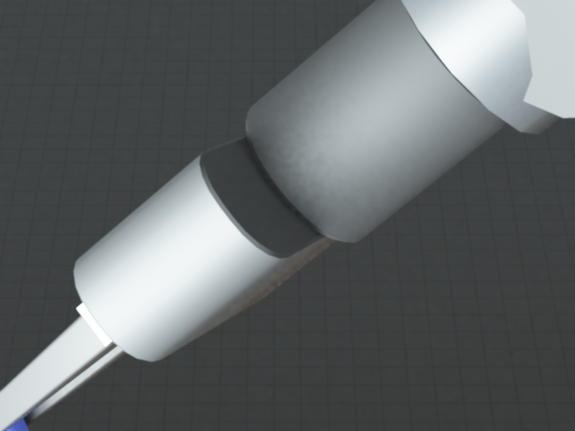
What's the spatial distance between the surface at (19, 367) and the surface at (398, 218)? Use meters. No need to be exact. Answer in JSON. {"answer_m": 0.63}
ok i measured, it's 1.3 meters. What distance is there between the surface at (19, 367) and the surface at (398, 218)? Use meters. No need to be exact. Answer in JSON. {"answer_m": 1.3}
